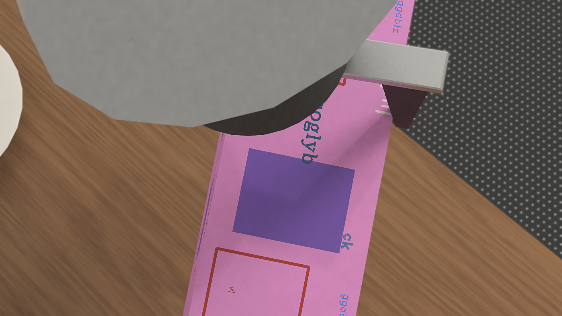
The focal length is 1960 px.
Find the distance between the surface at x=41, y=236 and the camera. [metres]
The surface at x=41, y=236 sits about 1.022 meters away.

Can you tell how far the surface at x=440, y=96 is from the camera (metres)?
Maybe 2.272 meters.

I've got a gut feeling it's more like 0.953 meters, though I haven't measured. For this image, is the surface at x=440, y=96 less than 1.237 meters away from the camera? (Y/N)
N.

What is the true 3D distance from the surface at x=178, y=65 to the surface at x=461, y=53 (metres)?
1.867 meters

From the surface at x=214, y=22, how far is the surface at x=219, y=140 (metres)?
It comes to 0.378 meters.

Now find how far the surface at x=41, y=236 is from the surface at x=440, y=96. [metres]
They're about 1.292 meters apart.

